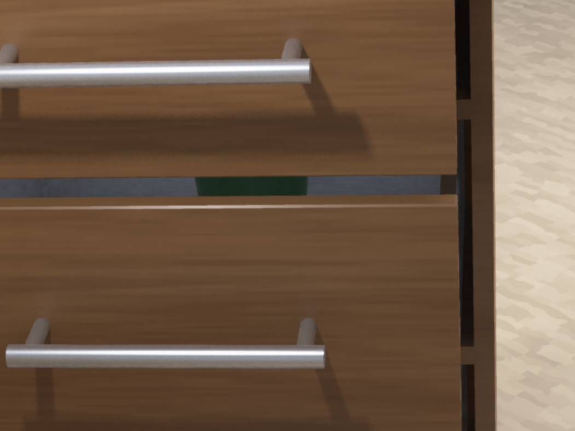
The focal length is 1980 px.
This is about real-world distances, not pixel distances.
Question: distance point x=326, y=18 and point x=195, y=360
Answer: About 17.2 cm.

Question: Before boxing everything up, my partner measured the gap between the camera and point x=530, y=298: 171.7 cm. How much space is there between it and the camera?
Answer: 171.7 cm.

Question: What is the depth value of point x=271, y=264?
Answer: About 93.8 cm.

